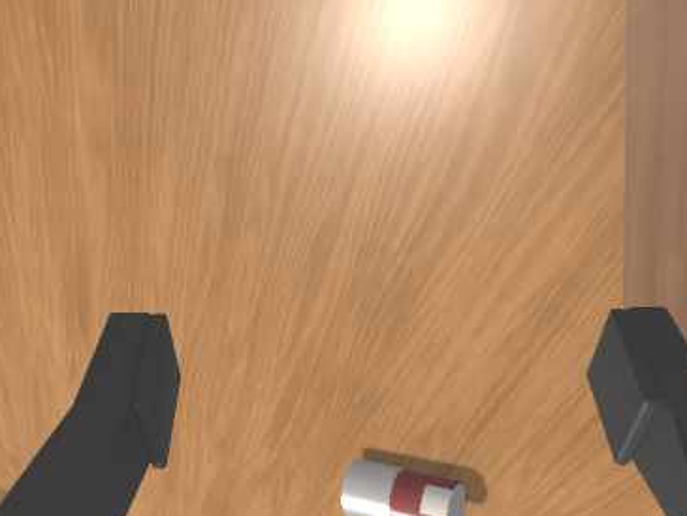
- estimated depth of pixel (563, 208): 0.225m
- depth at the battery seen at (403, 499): 0.328m
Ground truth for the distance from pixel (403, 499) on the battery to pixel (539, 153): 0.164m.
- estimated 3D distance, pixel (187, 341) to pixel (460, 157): 0.169m
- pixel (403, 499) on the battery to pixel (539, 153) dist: 0.164m
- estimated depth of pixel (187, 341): 0.329m
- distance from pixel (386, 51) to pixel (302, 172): 0.054m
